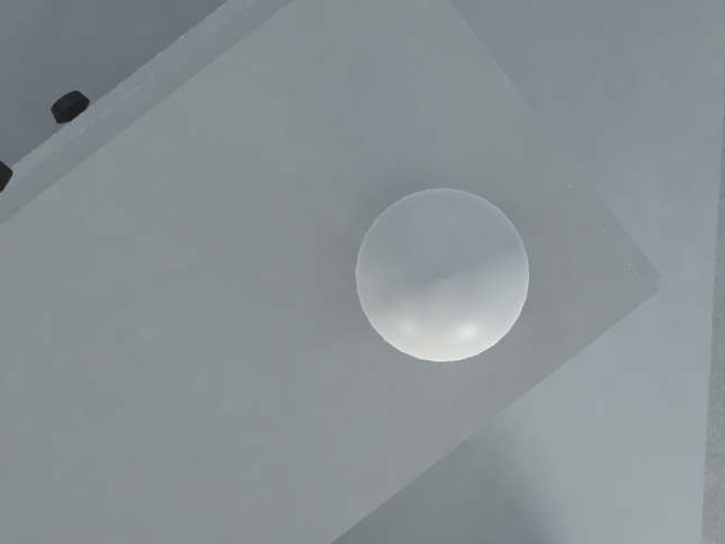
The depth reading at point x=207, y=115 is 14.7 in.
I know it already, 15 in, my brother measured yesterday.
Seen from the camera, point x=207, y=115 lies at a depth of 15 in.
